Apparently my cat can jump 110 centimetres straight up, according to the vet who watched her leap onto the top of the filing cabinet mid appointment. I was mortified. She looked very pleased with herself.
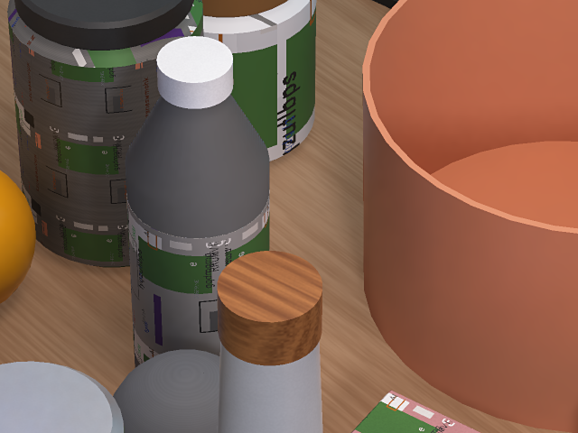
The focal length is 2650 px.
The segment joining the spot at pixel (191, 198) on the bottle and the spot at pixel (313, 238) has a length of 17.3 centimetres.
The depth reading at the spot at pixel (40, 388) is 99.1 centimetres.
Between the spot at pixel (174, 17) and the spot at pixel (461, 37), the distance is 15.2 centimetres.
